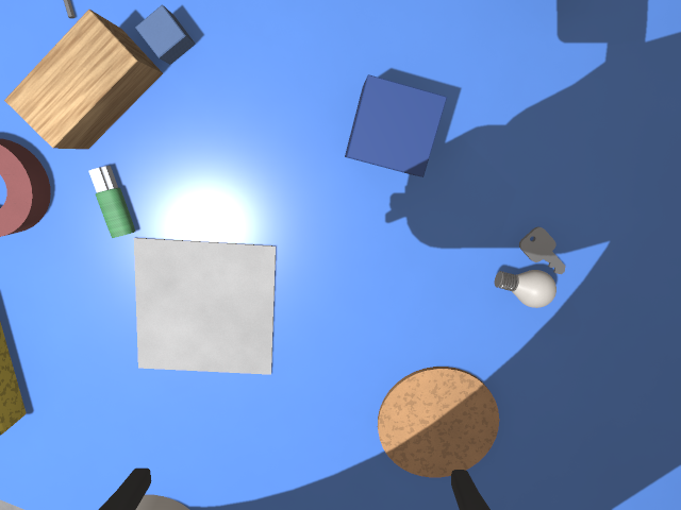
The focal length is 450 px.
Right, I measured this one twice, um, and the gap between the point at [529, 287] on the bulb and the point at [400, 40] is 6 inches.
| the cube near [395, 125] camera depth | 8 inches |
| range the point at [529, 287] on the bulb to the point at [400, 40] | 6 inches |
